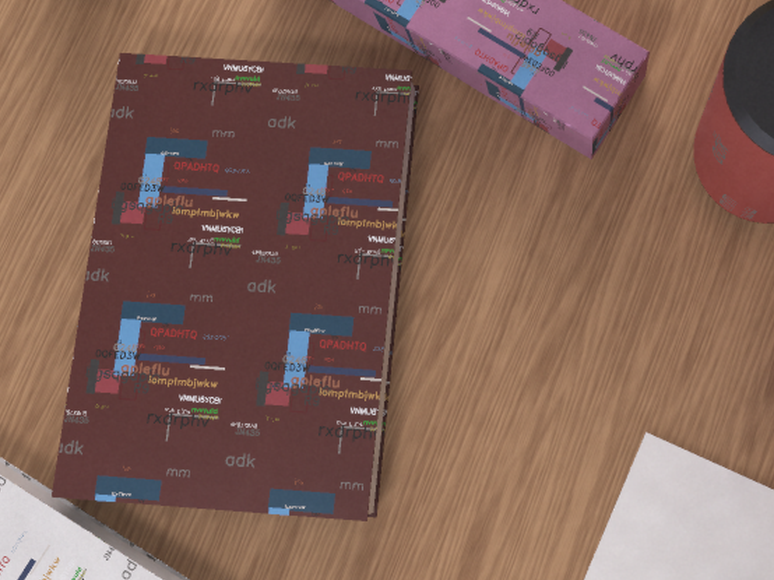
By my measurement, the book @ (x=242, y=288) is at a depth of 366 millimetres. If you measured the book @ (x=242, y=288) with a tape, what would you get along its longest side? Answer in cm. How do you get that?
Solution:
Depth: about 36.6 cm (given)
Edge pixels: (214, 509), (258, 62)
Size in the image = sqrt((258 - 214)^2 + (509 - 62)^2) = 449 px
Focal length: about 1170 px
Physical size = depth * size in the image / focal length = 36.6 * 449 / 1170 = 14.0 cm
